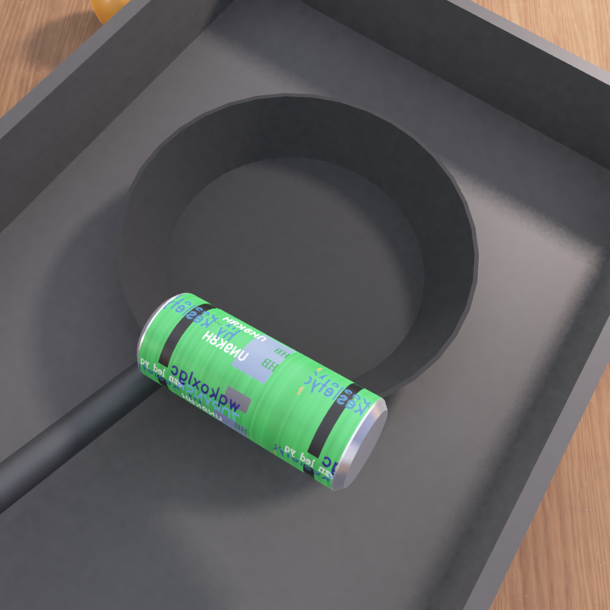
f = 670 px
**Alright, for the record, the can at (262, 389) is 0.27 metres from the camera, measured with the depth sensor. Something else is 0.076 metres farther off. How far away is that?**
That would be 0.346 metres.

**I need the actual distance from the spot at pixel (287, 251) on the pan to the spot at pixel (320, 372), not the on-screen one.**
Straight line: 0.129 metres.

